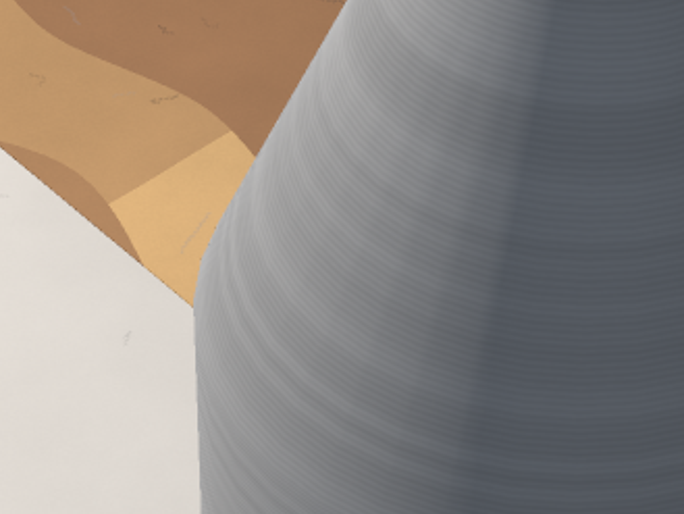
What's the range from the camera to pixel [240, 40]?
608 mm.
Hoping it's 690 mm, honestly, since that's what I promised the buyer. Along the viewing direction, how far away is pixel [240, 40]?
608 mm.
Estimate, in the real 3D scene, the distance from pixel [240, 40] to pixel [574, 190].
391 mm.
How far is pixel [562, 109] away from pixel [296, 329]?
38 mm.
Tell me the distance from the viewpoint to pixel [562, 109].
220 mm.
